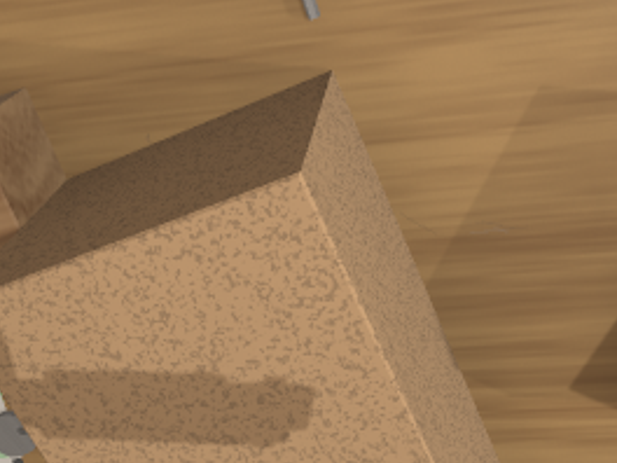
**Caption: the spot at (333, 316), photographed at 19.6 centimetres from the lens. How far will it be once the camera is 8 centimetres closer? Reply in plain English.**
That comes to 11.6 centimetres.

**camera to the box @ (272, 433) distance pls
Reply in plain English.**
Seen from the camera, the box @ (272, 433) lies at a depth of 21.1 centimetres.

